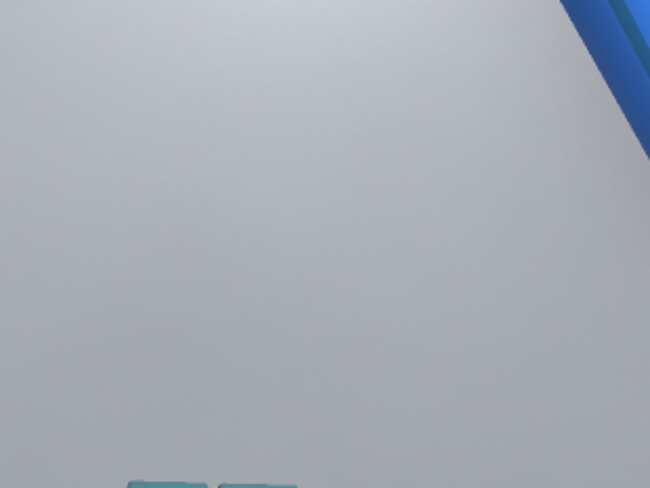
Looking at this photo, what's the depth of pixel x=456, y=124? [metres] It's about 0.123 meters away.
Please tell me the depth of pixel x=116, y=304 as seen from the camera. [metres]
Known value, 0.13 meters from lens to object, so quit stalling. The stated value is 0.13 meters.
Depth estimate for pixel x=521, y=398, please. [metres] Depth: 0.15 meters.
